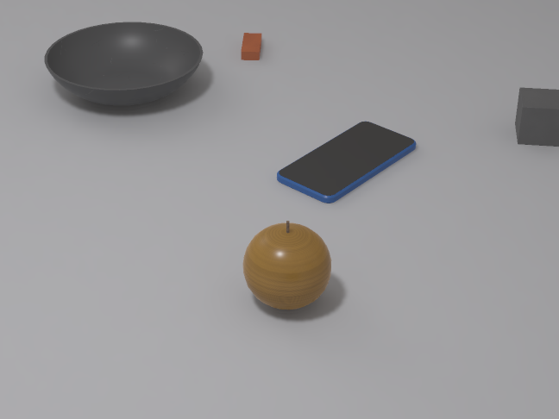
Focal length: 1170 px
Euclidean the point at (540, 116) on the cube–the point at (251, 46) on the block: 35.3cm
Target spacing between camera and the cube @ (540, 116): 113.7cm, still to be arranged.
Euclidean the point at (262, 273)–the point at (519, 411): 21.7cm
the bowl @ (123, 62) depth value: 130.1cm
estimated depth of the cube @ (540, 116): 114.8cm
